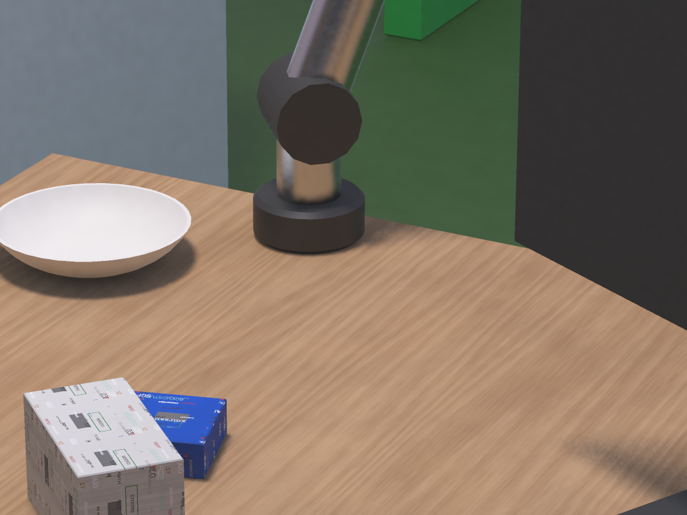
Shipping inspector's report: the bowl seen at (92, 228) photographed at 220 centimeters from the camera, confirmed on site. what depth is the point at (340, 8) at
212 centimeters
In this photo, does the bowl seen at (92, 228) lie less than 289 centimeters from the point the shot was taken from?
yes
